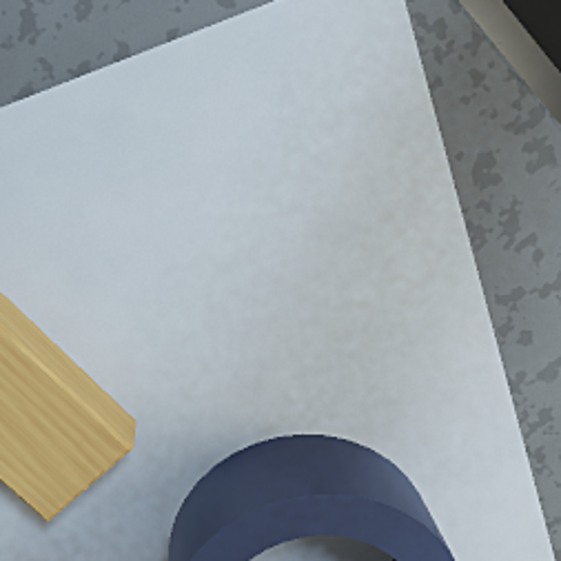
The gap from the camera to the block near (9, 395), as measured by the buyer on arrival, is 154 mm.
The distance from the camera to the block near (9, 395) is 154 mm.
